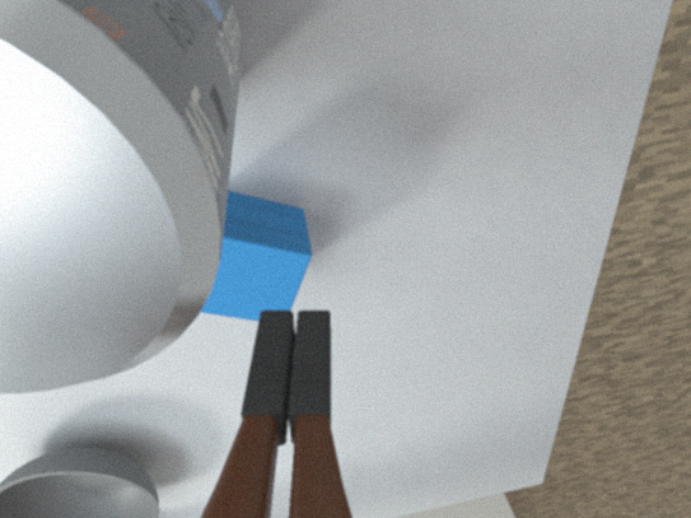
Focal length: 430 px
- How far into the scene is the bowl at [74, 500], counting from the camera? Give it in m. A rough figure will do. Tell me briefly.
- Maybe 0.29 meters.
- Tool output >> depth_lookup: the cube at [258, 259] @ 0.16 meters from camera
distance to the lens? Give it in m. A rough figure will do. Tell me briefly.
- 0.16 meters from the camera.
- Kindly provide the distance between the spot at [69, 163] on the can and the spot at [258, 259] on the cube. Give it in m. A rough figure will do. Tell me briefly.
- Straight line: 0.12 meters.
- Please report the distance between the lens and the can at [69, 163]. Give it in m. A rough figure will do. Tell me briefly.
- 0.04 meters from the camera.
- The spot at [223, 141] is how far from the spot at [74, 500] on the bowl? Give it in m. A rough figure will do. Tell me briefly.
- Straight line: 0.33 meters.
